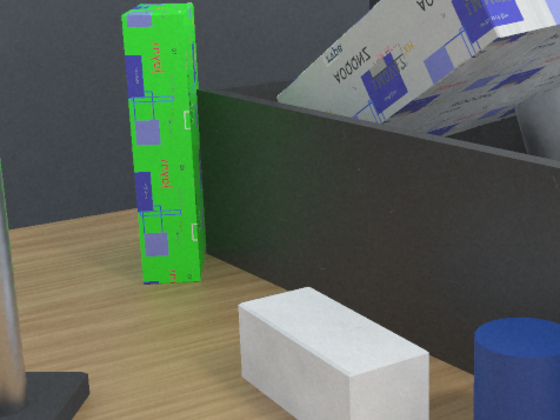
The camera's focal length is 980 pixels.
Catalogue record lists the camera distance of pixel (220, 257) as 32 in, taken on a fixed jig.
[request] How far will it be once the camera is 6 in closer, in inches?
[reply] 26 in
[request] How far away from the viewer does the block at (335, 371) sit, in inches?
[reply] 19.3 in
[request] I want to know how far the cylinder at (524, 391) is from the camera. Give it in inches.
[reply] 18.5 in
